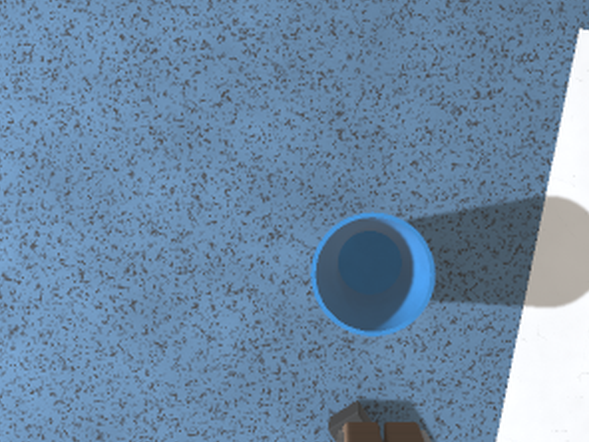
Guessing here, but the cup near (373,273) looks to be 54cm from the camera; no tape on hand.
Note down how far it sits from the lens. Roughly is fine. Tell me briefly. Its depth is about 43cm.
